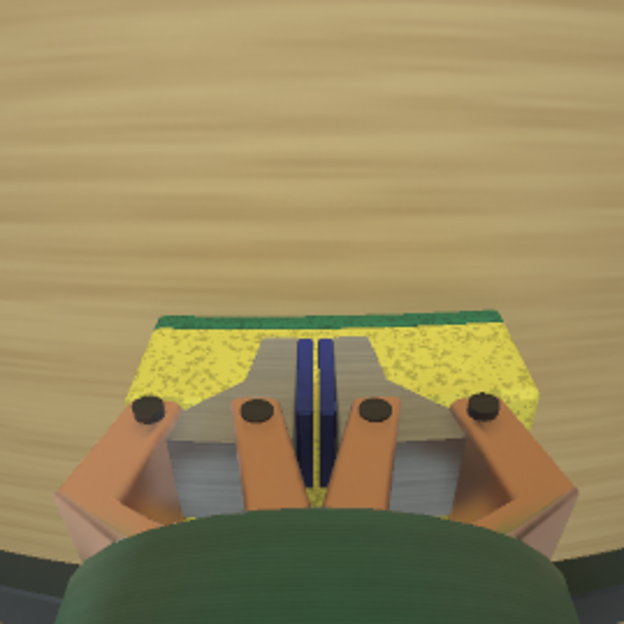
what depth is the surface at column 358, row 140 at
Roughly 5.7 inches
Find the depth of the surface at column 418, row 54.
Roughly 5.2 inches
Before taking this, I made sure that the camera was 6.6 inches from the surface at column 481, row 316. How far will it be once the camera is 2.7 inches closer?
3.9 inches
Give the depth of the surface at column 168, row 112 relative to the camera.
Roughly 5.5 inches
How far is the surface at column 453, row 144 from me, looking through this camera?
Roughly 5.7 inches
